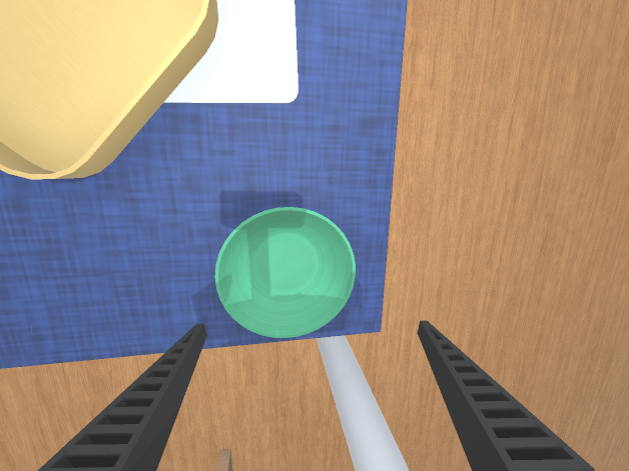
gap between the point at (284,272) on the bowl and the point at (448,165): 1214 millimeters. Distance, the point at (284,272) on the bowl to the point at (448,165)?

1214 millimeters

